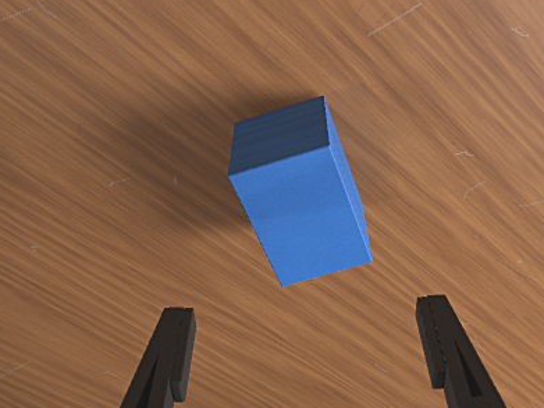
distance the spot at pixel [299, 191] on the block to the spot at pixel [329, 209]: 0.01 m
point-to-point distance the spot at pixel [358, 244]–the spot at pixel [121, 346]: 0.112 m
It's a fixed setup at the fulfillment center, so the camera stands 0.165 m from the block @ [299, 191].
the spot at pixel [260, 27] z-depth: 0.168 m
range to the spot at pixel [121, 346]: 0.242 m
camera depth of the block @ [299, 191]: 0.165 m
